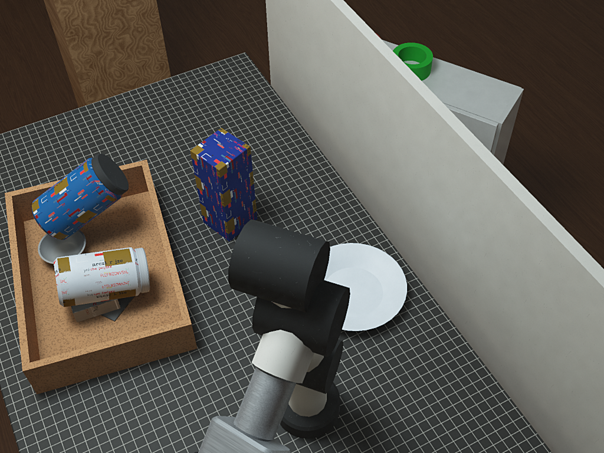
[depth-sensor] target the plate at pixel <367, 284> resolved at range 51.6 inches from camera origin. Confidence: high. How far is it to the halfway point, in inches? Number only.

25.8

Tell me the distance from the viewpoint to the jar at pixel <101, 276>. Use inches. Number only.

47.9

